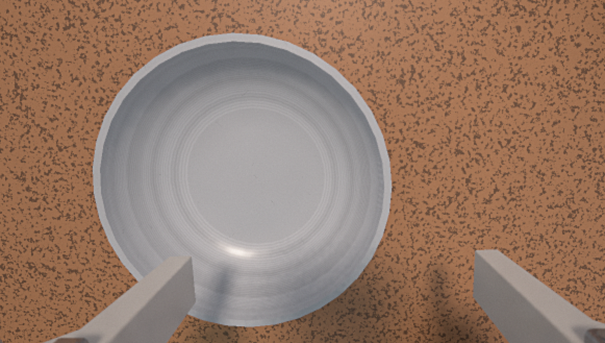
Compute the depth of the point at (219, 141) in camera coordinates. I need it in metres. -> 0.18 metres
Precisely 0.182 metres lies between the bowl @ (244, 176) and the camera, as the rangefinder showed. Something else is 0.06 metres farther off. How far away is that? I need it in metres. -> 0.242 metres
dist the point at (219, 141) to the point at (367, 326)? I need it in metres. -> 0.124 metres
